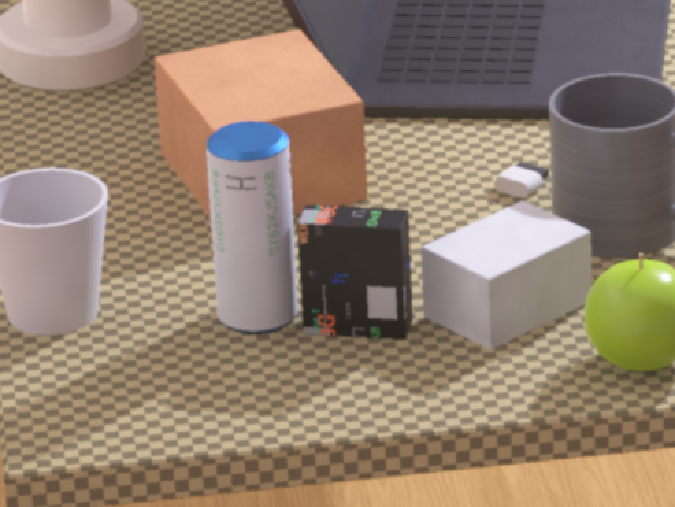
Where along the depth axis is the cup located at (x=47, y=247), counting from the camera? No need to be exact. 2.7 metres.
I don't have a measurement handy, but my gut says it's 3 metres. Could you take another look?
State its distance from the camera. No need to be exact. 2.7 metres.
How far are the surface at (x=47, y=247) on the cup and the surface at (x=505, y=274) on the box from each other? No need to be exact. 0.3 metres.
